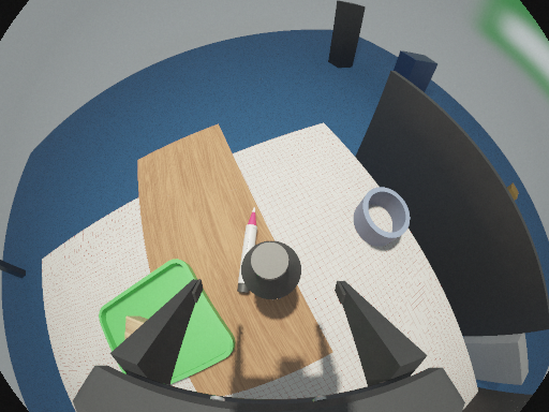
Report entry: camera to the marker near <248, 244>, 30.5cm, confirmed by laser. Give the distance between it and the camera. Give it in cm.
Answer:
30.5cm.
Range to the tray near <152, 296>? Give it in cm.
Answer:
27.5cm.
